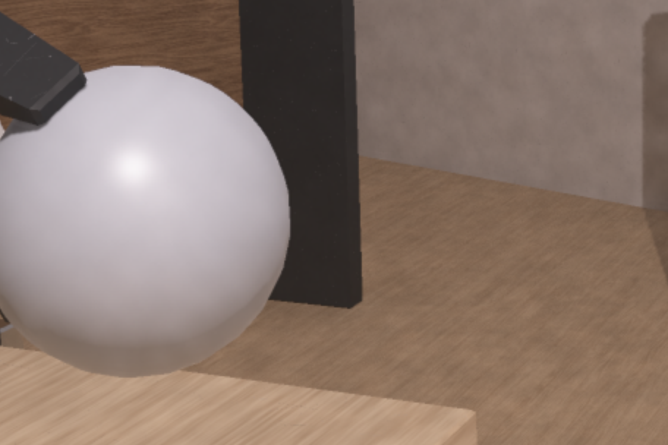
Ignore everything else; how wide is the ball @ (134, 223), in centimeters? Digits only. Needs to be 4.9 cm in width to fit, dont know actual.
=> 6.4
